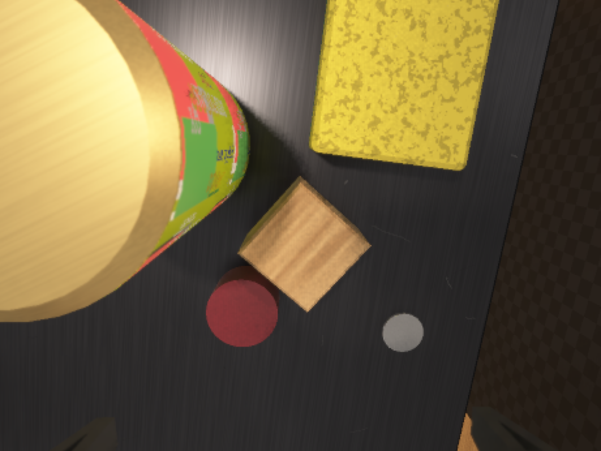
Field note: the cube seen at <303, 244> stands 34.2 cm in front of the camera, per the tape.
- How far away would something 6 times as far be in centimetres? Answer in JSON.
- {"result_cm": 205.2}
